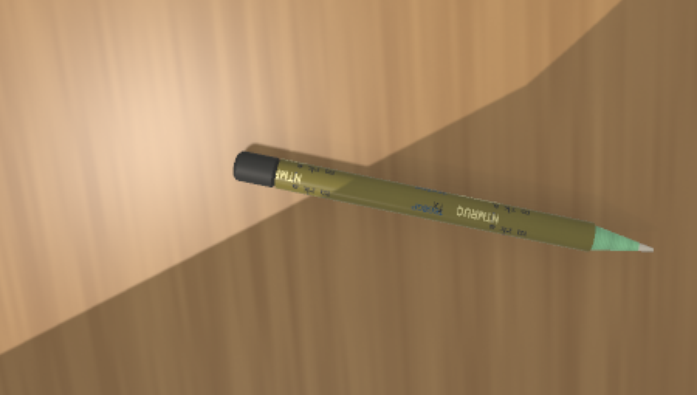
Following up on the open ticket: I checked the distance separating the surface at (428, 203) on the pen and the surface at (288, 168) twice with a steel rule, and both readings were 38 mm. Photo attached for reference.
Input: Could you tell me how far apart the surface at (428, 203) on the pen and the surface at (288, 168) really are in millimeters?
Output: Using the given value, 38 mm.
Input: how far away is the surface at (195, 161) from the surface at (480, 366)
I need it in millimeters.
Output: 100 mm
